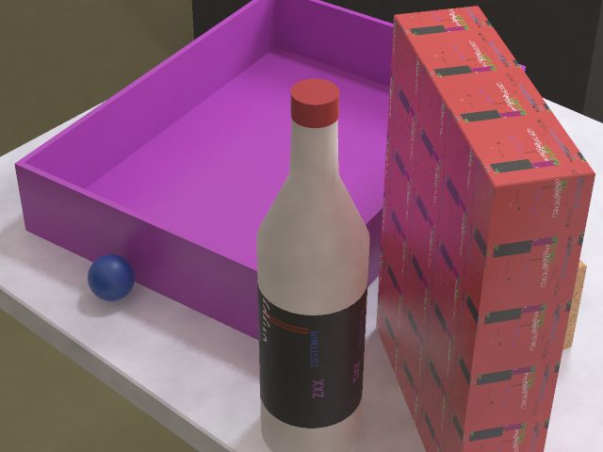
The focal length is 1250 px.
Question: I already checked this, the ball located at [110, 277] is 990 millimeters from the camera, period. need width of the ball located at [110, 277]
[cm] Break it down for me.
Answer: Distance ≈ 99.0 cm, as given
Edges: (88, 277), (134, 277)
Size in pixels = 134 − 88 = 46 px
Real size = distance × size in pixels ÷ focal length = 99.0 × 46 ÷ 1250 = 3.6 cm
